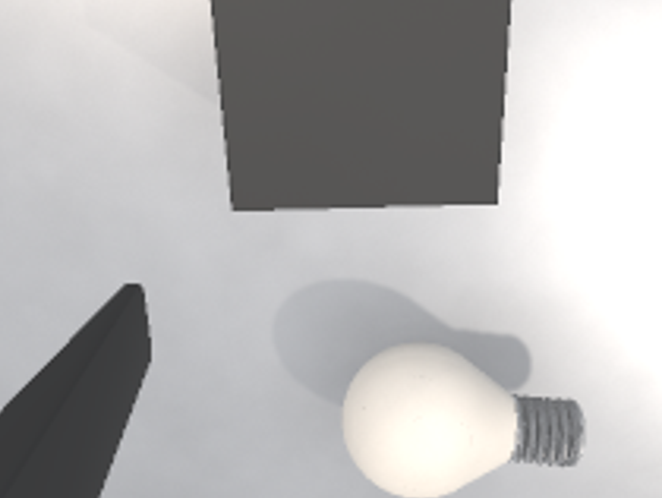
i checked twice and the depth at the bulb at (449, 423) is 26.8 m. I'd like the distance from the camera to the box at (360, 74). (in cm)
Somewhere near 19.6 cm.

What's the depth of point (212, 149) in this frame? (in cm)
Around 27.9 cm.

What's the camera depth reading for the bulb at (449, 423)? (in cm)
I think there's been a mix-up: it looks like 26.8 cm, not 26.8 m.

